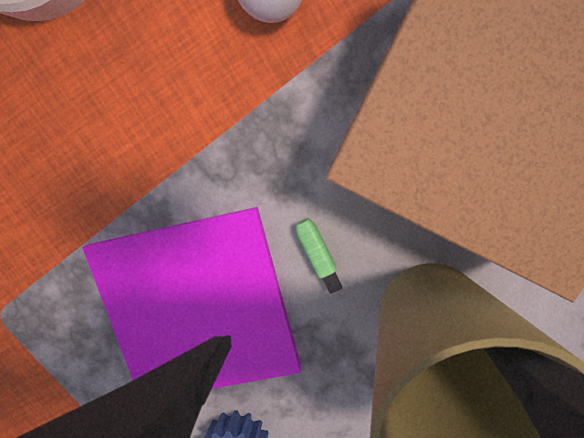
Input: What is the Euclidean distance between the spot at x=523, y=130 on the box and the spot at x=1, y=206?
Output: about 29.2 cm
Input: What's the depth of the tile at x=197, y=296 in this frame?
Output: about 25 cm
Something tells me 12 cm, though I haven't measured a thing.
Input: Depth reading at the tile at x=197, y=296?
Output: about 25 cm
